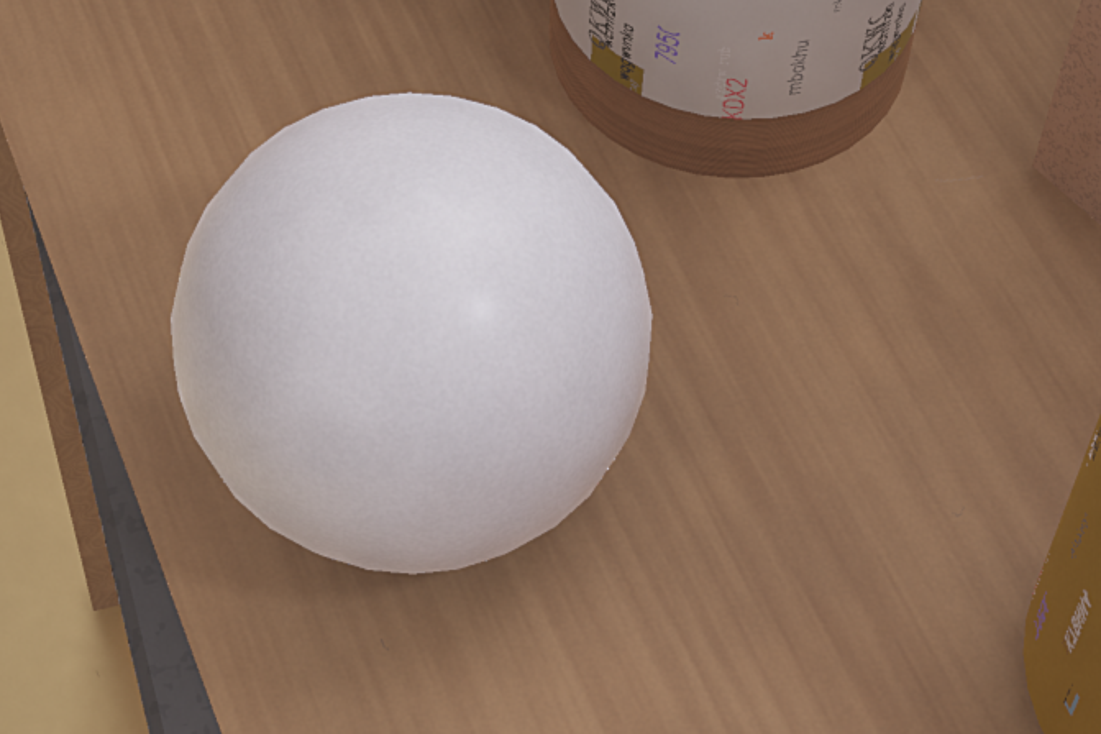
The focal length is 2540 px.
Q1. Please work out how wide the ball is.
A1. Just about 0.064 m.

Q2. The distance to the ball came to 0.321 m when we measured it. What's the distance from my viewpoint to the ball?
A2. The camera is 0.321 m from the ball.

